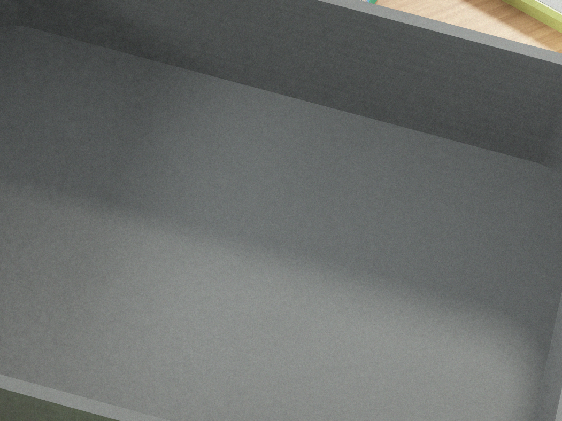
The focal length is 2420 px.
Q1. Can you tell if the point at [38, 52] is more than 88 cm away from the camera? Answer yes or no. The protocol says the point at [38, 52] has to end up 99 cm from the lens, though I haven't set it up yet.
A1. no

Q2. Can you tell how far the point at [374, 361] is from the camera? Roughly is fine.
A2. 69 cm

